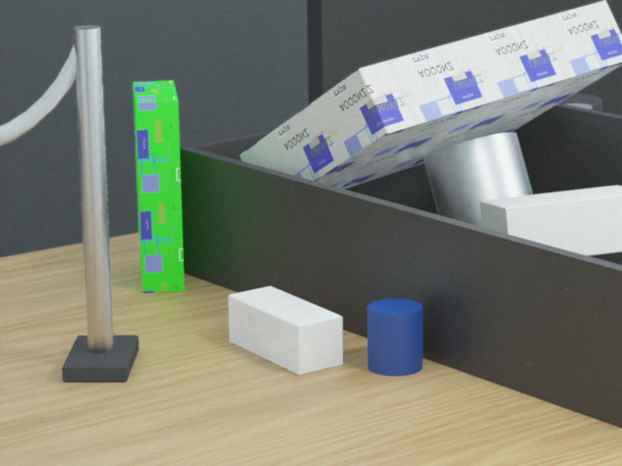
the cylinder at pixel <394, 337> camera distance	159 cm
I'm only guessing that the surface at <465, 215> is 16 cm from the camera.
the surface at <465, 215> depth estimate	187 cm
